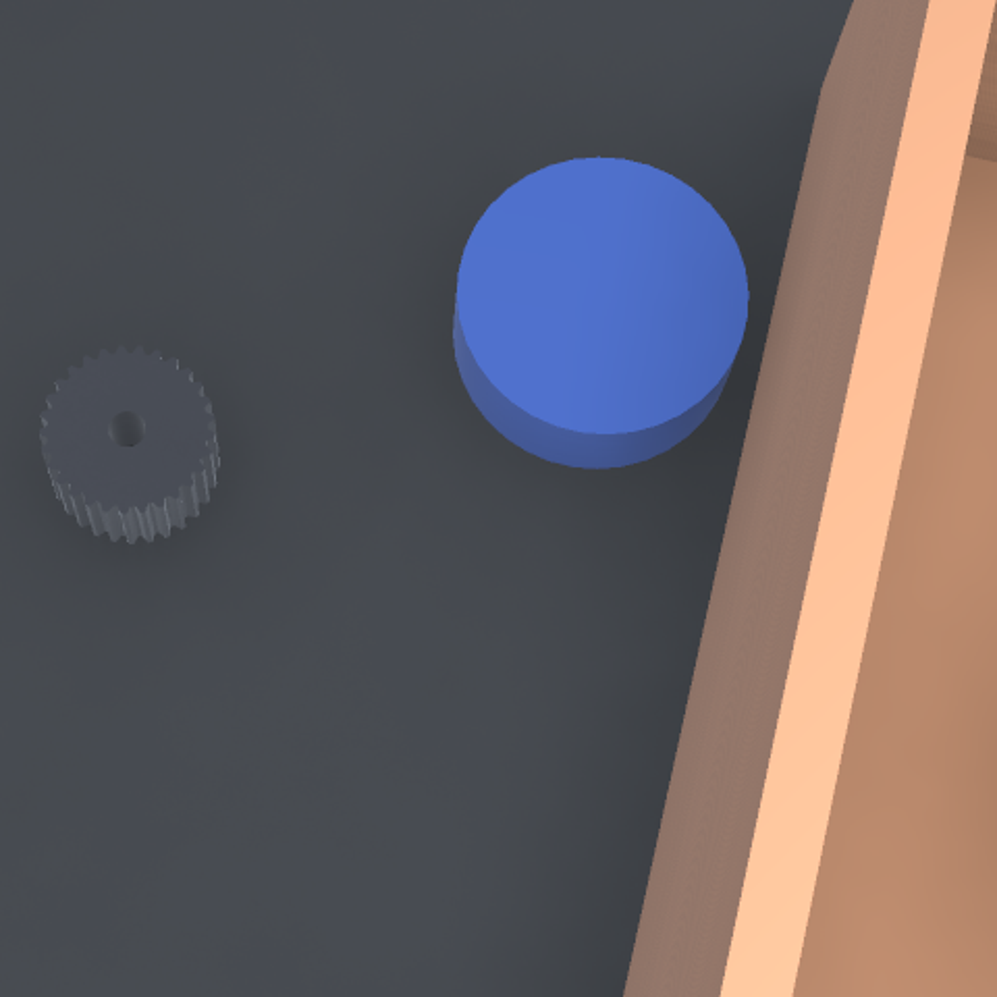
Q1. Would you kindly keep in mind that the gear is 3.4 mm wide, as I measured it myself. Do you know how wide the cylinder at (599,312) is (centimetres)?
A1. about 5.8 cm

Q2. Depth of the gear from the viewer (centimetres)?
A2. about 64.8 cm

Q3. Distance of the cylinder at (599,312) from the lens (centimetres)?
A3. about 65 cm

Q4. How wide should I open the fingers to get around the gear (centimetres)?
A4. It looks closer to 3.4 cm, so I'd double-check that 3.4 mm.

